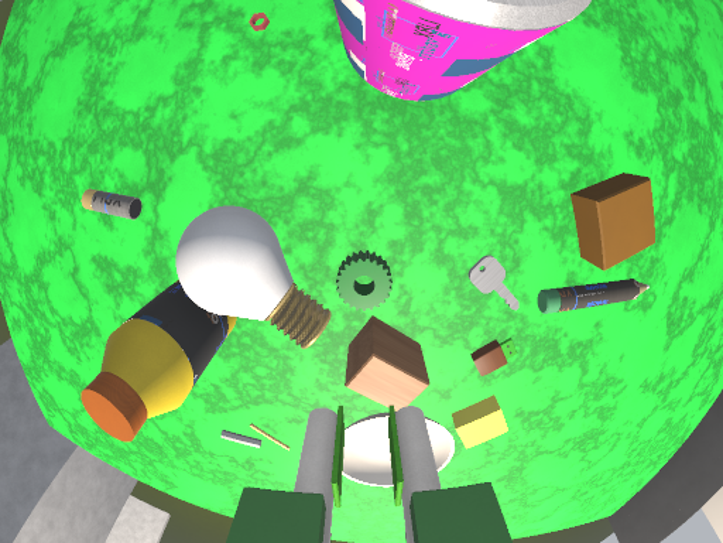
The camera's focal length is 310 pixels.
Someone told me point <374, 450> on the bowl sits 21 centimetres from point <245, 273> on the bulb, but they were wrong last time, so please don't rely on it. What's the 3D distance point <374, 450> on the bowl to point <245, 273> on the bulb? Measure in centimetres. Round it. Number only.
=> 19
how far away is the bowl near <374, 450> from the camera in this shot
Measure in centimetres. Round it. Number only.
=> 23
